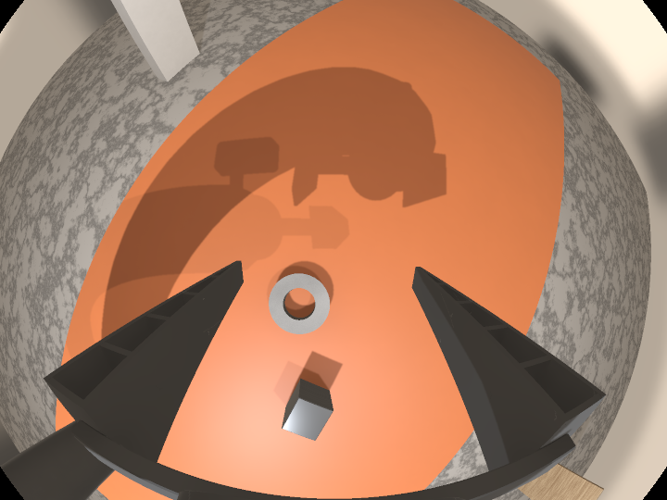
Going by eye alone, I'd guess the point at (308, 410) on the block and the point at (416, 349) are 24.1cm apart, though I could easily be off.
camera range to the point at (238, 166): 27.1cm
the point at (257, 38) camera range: 126.3cm
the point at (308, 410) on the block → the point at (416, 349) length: 14cm
